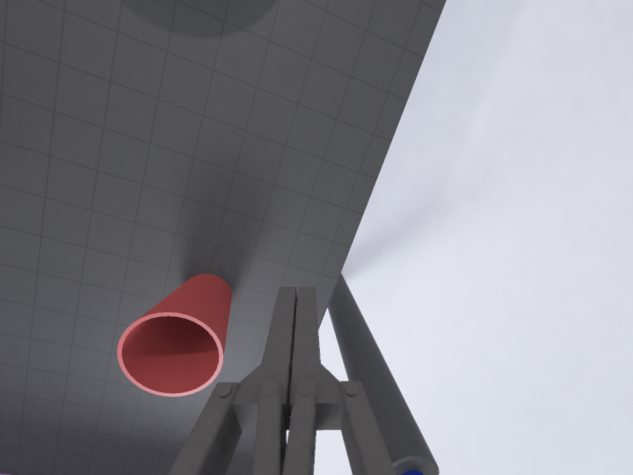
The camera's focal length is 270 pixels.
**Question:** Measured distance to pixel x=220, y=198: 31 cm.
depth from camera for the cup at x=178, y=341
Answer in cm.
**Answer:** 29.6 centimeters.

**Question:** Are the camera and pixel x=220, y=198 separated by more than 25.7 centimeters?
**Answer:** yes

